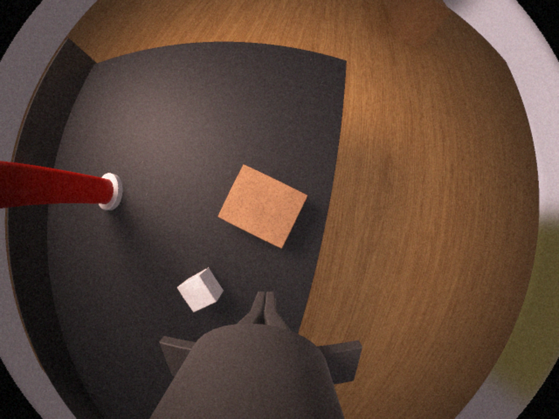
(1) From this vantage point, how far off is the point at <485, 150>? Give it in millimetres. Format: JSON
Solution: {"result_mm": 1062}
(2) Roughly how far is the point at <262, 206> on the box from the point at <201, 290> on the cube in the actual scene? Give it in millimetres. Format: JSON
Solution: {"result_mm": 187}
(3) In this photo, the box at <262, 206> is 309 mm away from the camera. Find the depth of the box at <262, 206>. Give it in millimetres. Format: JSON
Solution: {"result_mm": 309}
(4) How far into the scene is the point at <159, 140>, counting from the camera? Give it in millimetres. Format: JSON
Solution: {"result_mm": 343}
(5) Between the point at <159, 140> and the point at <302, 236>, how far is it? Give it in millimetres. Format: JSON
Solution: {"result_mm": 352}
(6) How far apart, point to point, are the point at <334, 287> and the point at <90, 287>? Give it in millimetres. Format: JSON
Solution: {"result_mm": 1014}
